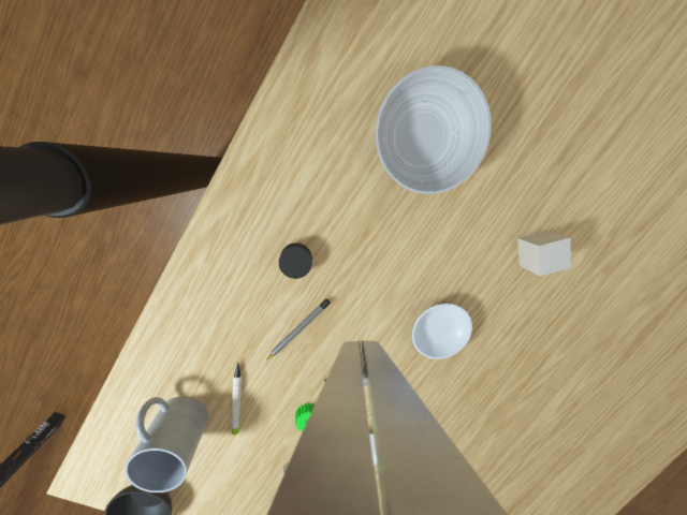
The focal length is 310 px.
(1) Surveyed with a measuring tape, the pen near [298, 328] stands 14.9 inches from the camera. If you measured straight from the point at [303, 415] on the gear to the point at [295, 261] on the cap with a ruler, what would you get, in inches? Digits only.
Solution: 8.5
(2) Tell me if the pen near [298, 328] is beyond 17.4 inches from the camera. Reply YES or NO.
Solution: NO.
